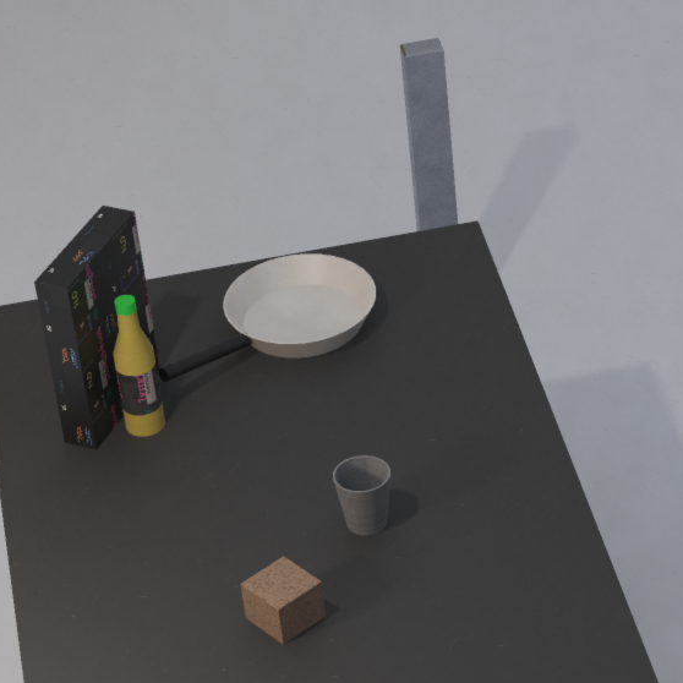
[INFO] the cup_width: 0.07 m
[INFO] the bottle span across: 0.06 m
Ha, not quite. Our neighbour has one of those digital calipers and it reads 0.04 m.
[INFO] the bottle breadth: 0.04 m
